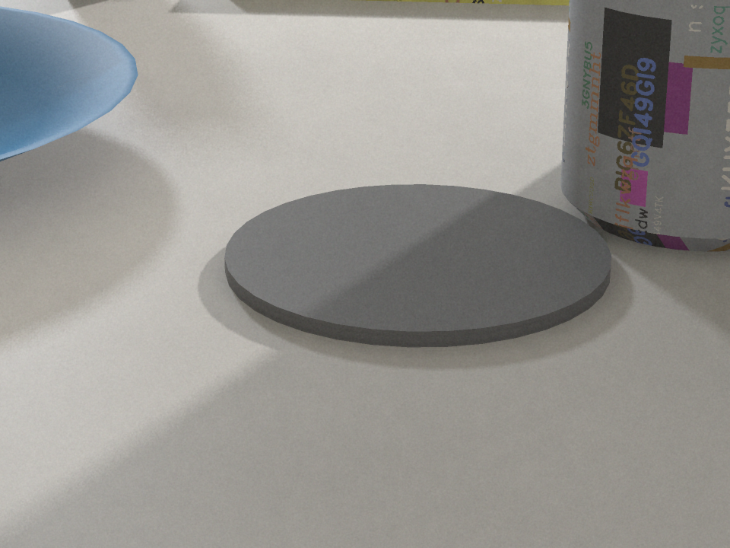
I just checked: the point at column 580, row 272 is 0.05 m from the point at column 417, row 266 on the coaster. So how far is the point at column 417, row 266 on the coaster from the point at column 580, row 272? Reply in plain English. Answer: Straight line: 0.05 m.
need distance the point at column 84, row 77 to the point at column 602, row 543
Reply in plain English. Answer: It comes to 0.346 m.
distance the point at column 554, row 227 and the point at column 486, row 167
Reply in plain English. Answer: It comes to 0.076 m.
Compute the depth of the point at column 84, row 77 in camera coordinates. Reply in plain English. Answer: That's 0.649 m.
